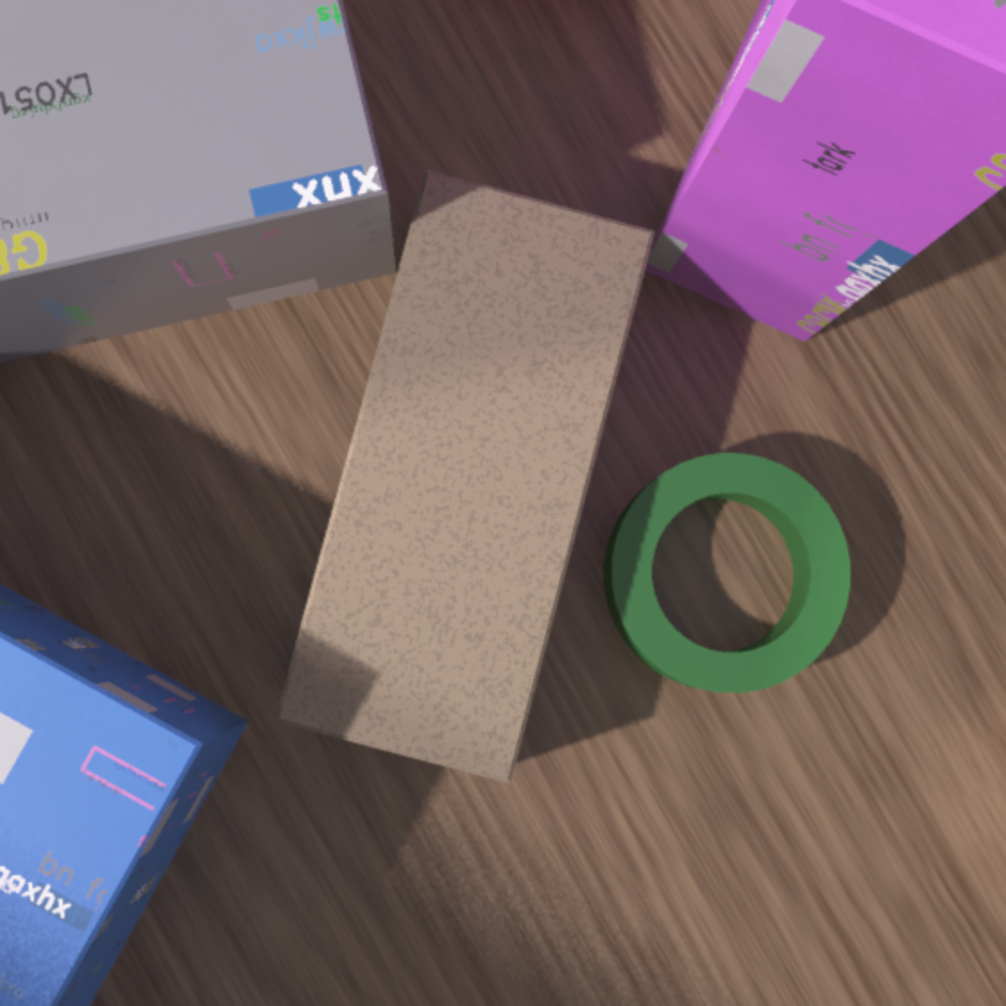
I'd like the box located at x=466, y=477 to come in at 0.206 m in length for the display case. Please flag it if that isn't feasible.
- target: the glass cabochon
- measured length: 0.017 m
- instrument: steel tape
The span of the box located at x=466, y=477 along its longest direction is 0.107 m.
